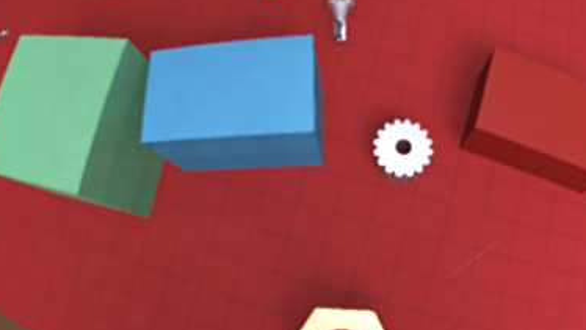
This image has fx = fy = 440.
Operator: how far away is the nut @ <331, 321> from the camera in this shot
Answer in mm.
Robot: 137 mm
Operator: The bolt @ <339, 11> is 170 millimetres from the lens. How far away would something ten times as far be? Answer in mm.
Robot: 1700 mm
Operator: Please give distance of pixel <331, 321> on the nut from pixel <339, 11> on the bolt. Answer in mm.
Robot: 117 mm
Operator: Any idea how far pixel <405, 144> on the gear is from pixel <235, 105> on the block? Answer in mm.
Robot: 61 mm
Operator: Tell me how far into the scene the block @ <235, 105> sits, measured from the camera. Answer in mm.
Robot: 132 mm
